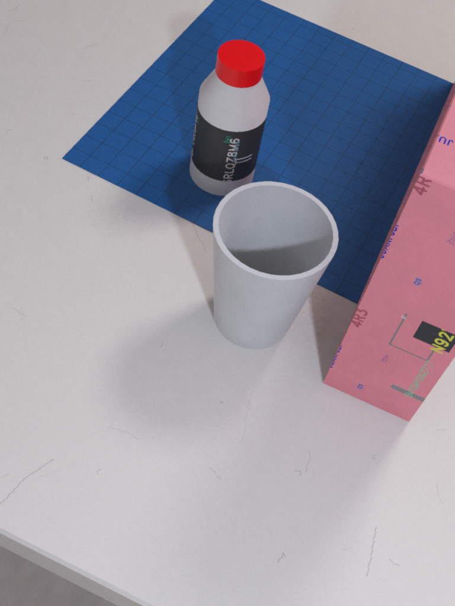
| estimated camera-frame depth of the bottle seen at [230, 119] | 52 cm |
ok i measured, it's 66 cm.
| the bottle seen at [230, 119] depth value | 66 cm |
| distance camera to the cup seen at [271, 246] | 64 cm |
